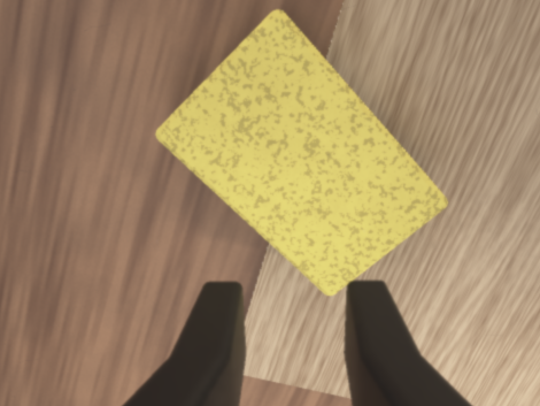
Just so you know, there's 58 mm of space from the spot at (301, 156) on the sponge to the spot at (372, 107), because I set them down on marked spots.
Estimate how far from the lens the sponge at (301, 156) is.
229 mm
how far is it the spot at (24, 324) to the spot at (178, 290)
108 mm
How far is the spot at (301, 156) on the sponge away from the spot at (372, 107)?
58 mm
